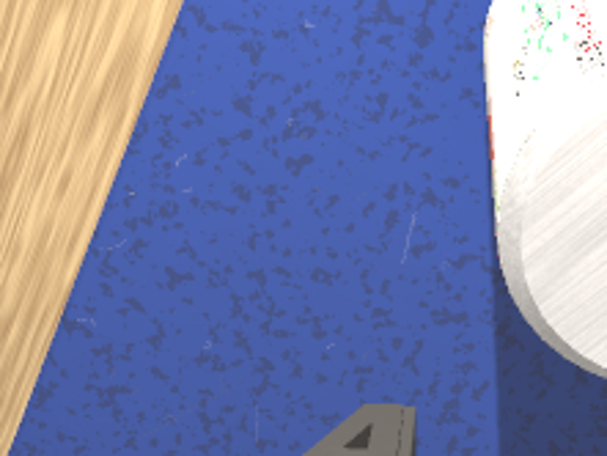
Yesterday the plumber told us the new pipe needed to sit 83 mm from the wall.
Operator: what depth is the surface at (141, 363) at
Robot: The depth is 383 mm.
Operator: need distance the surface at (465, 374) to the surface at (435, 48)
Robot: Estimated: 102 mm.
